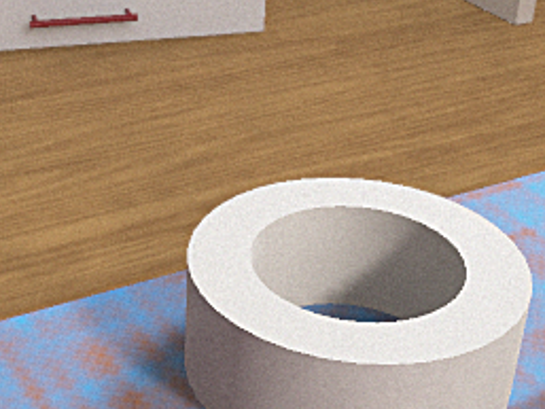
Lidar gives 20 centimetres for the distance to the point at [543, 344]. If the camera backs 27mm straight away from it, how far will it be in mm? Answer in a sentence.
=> That would be 227mm.
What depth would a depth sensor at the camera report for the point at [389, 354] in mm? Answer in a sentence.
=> The camera sees the point at [389, 354] at a depth of 162mm.
